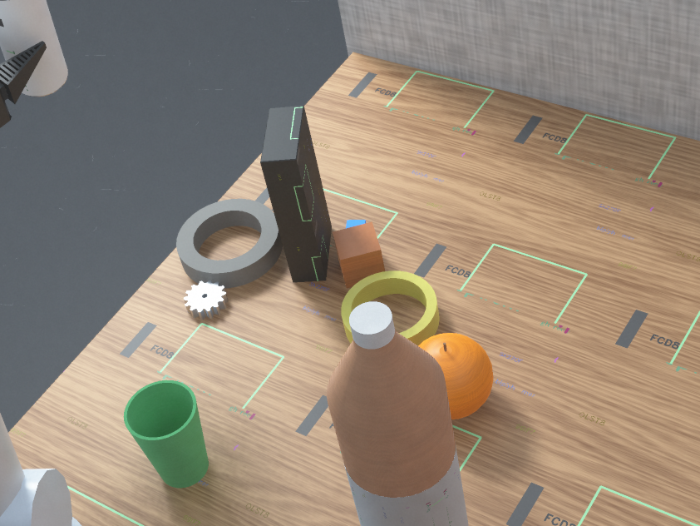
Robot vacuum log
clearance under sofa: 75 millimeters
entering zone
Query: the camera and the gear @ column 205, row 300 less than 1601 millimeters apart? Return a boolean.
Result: true
